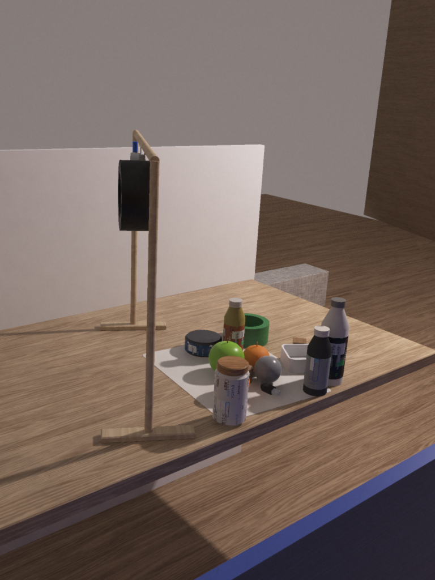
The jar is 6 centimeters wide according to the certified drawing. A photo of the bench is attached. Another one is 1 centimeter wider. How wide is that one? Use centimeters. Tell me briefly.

That would be 7 centimeters.

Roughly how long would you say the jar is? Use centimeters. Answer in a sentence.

The span of the jar along its longest direction is 12.4 centimeters.

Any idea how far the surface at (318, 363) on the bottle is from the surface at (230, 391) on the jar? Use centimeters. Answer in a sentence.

The straight-line distance between the surface at (318, 363) on the bottle and the surface at (230, 391) on the jar is 22.2 centimeters.

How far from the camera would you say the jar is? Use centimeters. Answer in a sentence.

Along the camera's viewing axis, the jar is 108.4 centimeters out.

